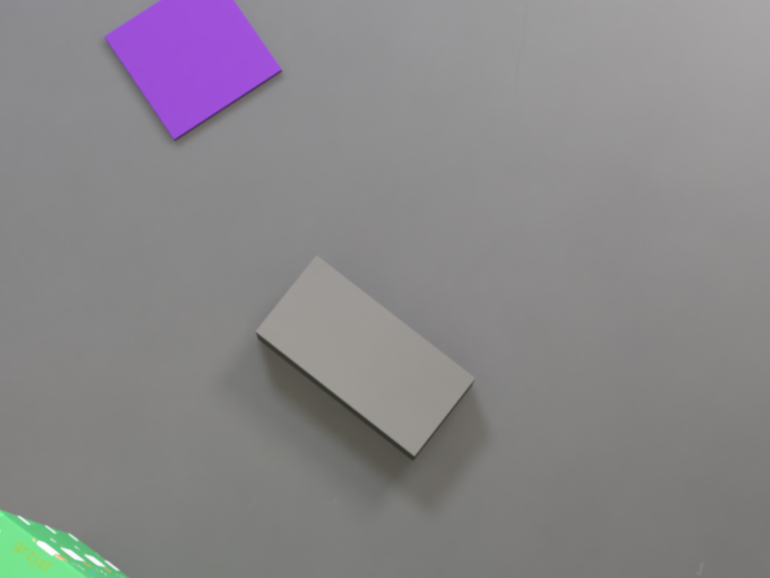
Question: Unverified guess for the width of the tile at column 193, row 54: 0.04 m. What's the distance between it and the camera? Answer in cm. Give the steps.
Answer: Physical size: about 4.8 cm
Edges: (140, 89), (246, 18)
Apparent size = sqrt((246 - 140)^2 + (89 - 18)^2) = 128 px
Focal length: about 1990 px
Depth = focal length * physical size / apparent size = 1990 * 4.8 / 128 = 74.6 cm
